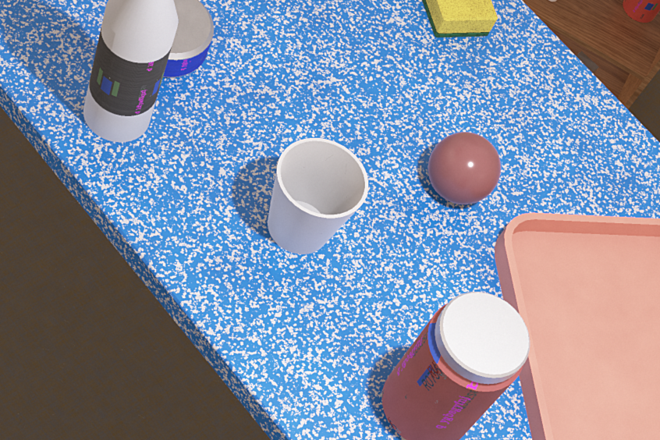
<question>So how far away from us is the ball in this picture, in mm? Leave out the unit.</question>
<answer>1226</answer>
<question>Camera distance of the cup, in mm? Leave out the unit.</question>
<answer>1214</answer>
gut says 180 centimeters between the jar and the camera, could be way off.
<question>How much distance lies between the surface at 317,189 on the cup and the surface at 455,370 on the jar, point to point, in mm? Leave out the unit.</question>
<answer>253</answer>
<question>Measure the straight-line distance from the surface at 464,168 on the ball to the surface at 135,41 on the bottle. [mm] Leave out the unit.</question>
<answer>321</answer>
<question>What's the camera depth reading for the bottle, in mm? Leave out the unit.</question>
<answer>1097</answer>
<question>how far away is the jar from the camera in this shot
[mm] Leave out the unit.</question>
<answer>1033</answer>
